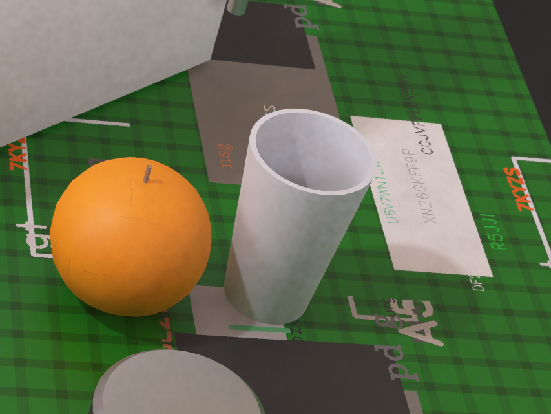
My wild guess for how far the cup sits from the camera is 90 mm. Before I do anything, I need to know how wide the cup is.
57 mm

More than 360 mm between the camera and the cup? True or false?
True

